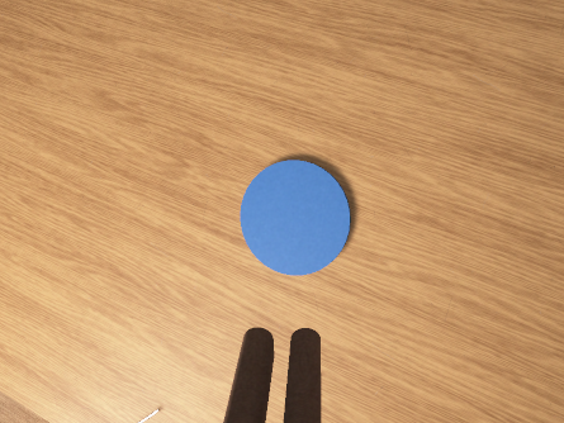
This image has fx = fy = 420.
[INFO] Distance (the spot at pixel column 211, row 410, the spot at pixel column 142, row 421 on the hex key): 7.4 cm
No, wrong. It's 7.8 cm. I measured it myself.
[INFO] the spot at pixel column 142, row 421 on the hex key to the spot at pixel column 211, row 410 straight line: 7.8 cm
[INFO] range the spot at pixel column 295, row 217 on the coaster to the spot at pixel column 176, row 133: 14 cm
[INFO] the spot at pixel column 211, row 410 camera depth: 40.9 cm
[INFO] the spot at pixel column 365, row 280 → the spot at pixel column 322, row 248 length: 4.4 cm
